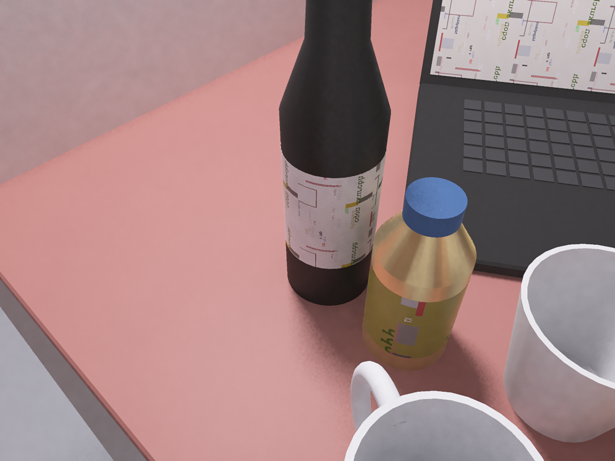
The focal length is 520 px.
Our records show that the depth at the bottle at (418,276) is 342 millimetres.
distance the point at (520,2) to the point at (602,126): 181 millimetres
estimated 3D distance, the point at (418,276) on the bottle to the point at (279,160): 309 millimetres
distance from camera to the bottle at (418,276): 342 millimetres
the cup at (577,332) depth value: 413 millimetres
